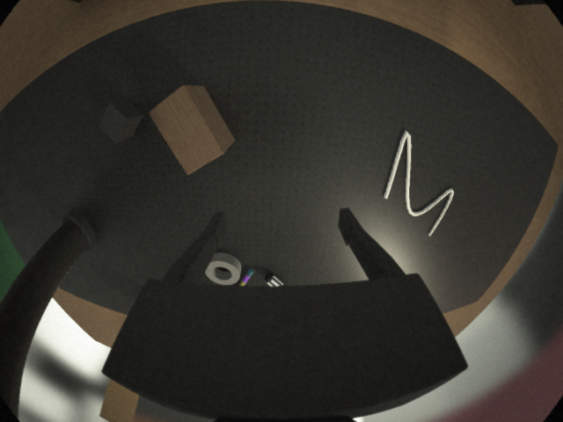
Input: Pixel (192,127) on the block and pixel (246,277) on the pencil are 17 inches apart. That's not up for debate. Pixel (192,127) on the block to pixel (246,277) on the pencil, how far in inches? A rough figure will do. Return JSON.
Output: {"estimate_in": 17}
